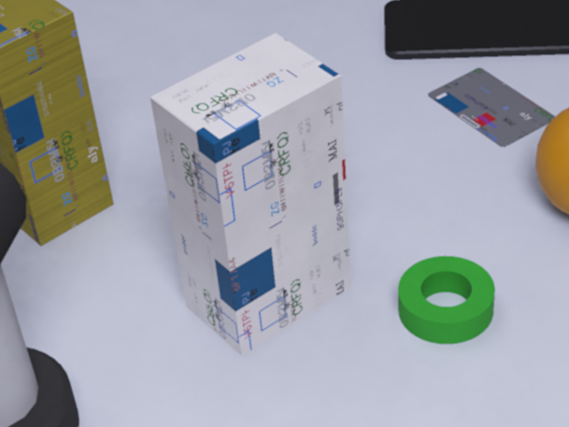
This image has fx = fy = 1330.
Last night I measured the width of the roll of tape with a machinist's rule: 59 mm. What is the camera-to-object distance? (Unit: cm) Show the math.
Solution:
Actual span ~ 5.9 cm (your figure)
Endpoints: (398, 300), (493, 300)
Apparent span = 493 - 398 = 95 px
Depth = focal length * actual span / apparent span = 1330 * 5.9 / 95 = 82.6 cm
